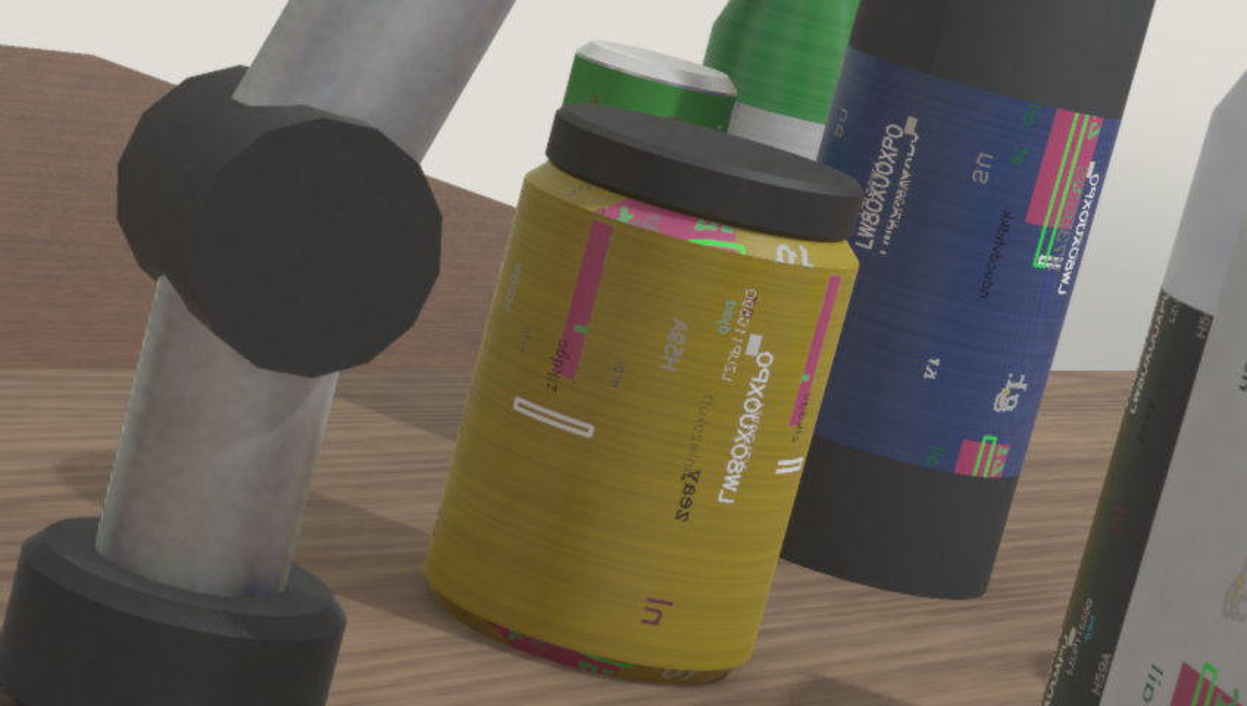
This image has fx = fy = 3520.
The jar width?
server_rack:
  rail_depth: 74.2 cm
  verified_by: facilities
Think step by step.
Depth ≈ 90.3 cm
Endpoints: (479, 355), (809, 441)
Size in pixels = sqrt((809 - 479)^2 + (441 - 355)^2) = 341 px
Actual size = depth * size in pixels / focal length = 90.3 * 341 / 3520 = 8.7 cm
